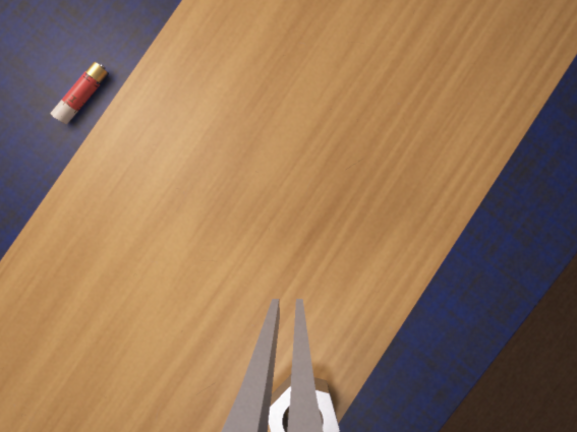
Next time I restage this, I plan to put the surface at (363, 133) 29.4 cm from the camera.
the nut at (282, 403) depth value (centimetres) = 20.5
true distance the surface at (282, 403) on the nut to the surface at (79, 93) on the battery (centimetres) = 23.1
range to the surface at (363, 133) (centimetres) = 23.5
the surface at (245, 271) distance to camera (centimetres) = 23.2
